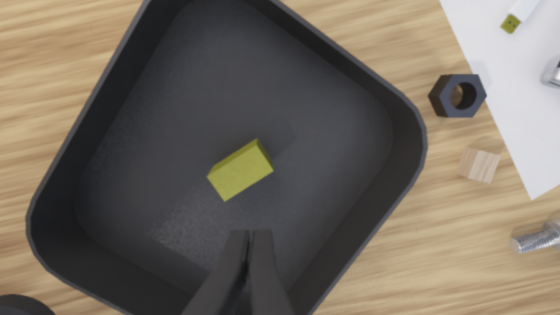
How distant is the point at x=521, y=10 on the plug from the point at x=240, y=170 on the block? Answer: 284 mm
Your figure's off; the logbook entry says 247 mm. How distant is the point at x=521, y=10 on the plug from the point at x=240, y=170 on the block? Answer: 247 mm
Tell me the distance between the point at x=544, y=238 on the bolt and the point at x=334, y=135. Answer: 203 mm
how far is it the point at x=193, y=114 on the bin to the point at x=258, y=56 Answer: 69 mm
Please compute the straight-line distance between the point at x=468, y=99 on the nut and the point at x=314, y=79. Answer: 125 mm
